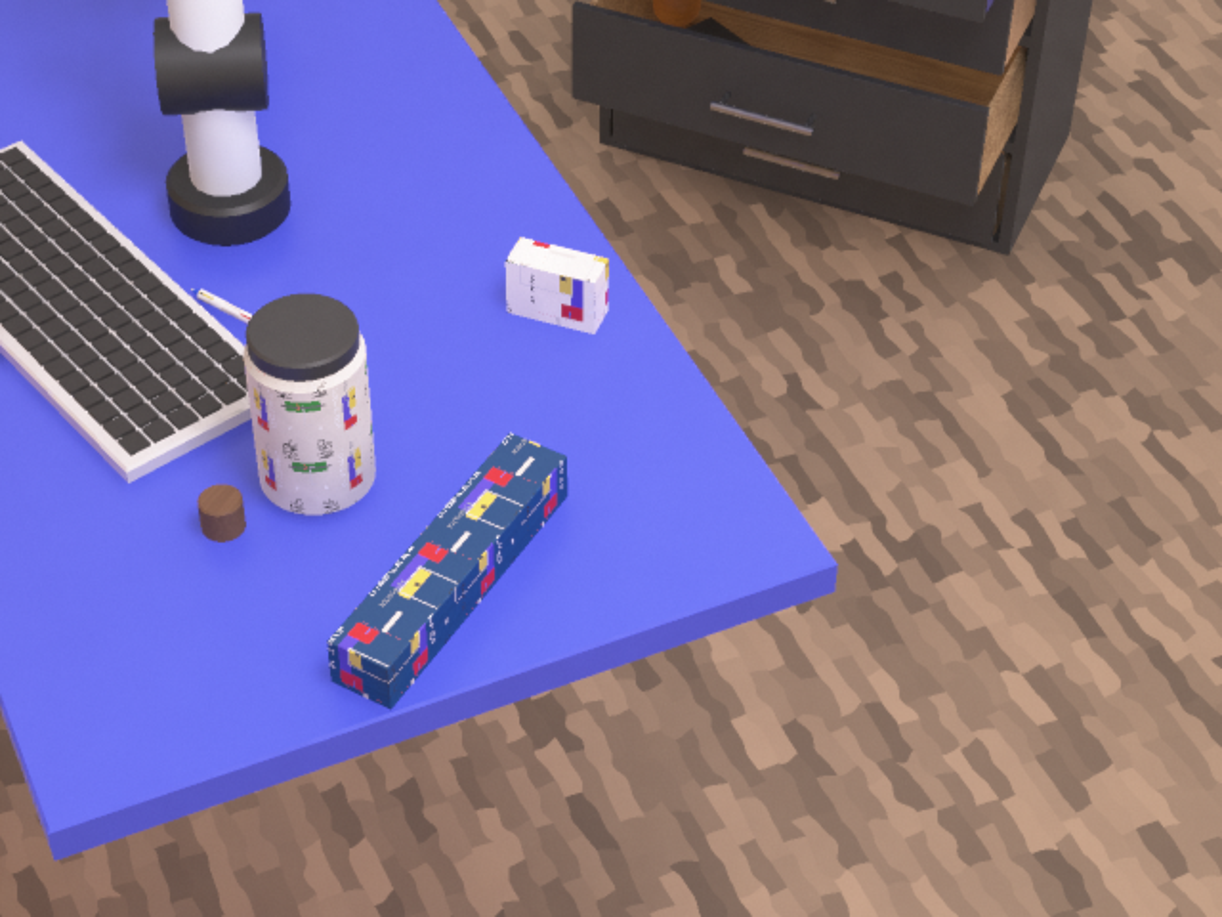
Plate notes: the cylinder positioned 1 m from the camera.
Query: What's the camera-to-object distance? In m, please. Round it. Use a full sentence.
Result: Measured from the camera, the cylinder is 1 m away.
